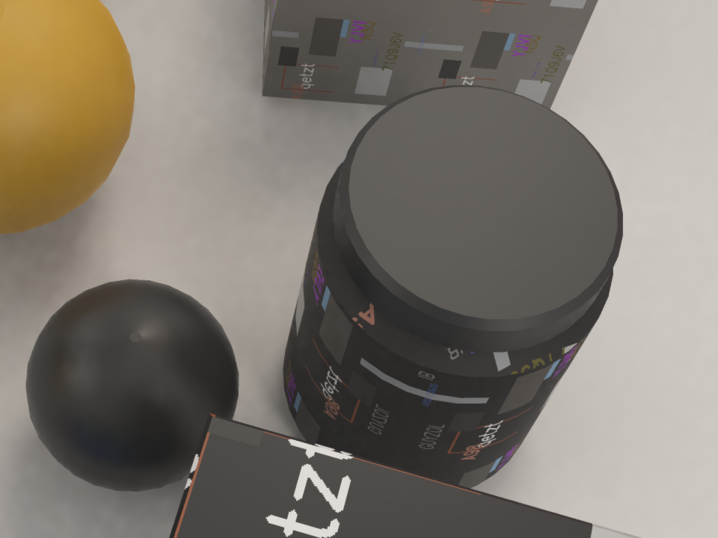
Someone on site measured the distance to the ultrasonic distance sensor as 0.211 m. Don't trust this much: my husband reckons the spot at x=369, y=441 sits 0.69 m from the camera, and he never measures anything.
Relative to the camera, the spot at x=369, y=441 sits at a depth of 0.407 m.
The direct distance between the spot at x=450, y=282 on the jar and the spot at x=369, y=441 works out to 0.072 m.
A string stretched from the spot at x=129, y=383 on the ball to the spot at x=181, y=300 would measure 0.03 m.
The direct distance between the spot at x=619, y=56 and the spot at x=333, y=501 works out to 0.305 m.
